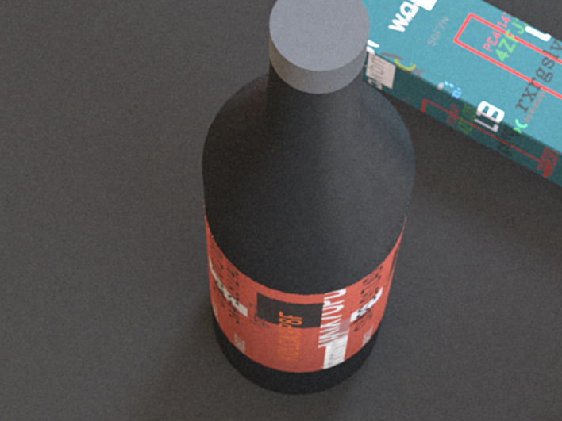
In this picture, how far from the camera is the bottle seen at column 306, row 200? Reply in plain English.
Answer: Estimated at 631 mm.
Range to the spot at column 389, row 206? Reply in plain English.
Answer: Roughly 652 mm from the viewpoint.
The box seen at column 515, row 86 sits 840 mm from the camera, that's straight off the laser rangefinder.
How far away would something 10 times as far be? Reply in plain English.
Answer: That comes to 8400 mm.
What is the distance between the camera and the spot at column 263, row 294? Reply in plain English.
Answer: The camera is 695 mm from the spot at column 263, row 294.
